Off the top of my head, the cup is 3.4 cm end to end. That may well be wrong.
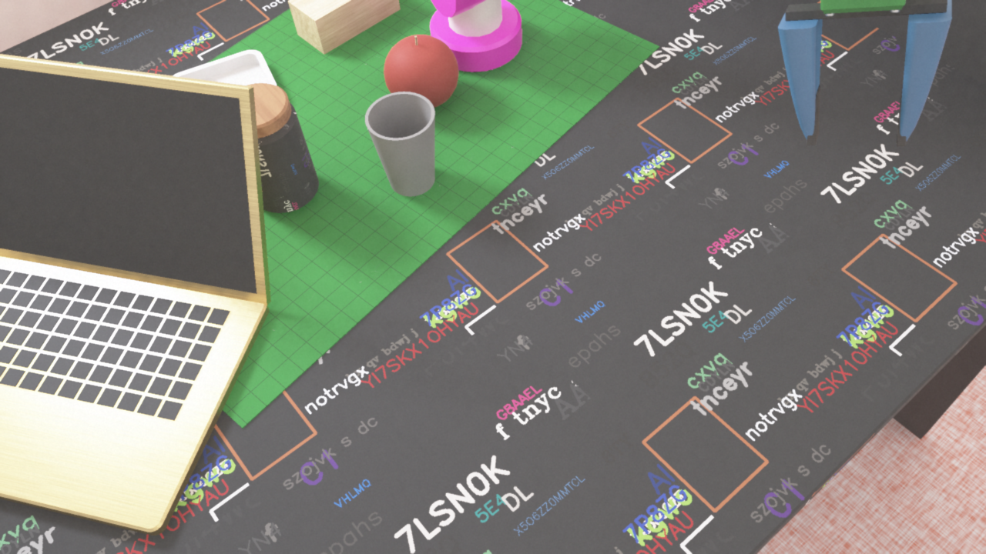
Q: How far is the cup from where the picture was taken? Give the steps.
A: Actual span ≈ 9.9 cm
Edges: (399, 92), (401, 194)
Span in the image = √((401 − 399)² + (194 − 92)²) = 102 px
Focal length ≈ 820 px
Depth = focal length × actual span ÷ span in the image = 820 × 9.9 ÷ 102 = 79.6 cm
